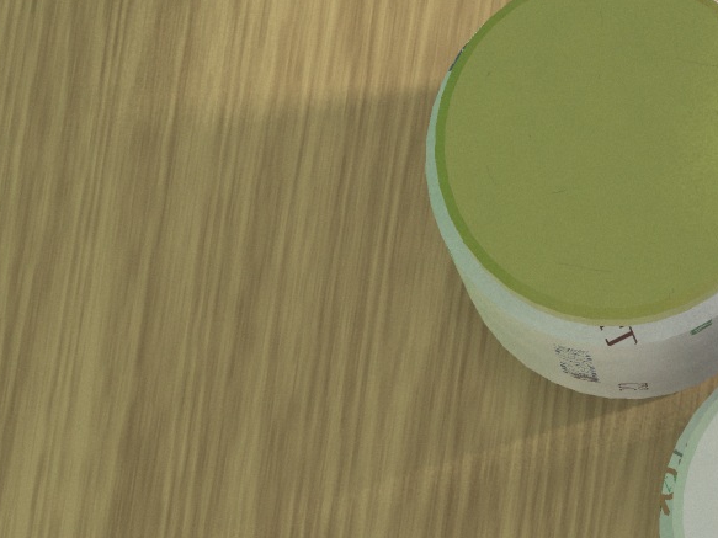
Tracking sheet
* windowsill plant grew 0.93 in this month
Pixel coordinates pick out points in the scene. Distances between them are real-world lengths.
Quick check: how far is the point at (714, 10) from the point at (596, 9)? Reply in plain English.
~0.9 in

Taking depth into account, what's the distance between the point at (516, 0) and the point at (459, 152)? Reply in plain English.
Looks like 1.2 in.

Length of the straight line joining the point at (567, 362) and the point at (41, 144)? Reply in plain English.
The distance is about 5.6 in.

